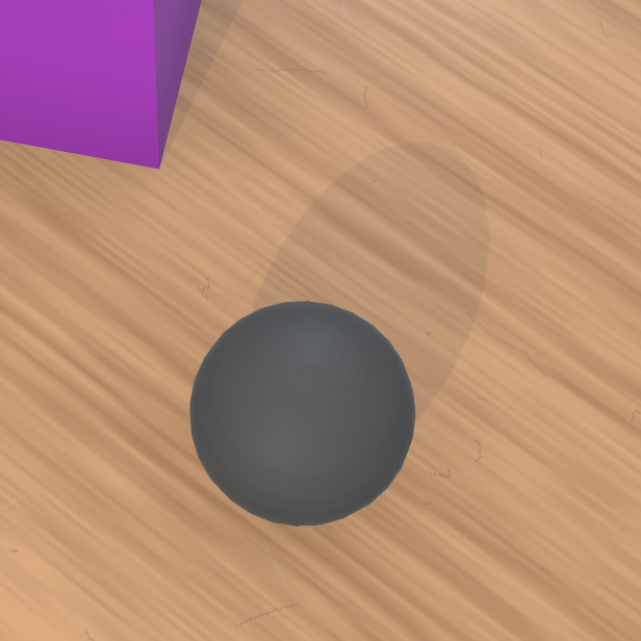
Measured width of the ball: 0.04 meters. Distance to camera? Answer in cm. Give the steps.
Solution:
Actual size = 4.0 cm (as stated)
Endpoints: (190, 413), (415, 413)
Size in pixels = 415 - 190 = 225 px
Focal length ≈ 1650 px
Depth = focal length × actual size / size in pixels = 1650 × 4.0 / 225 = 29.3 cm
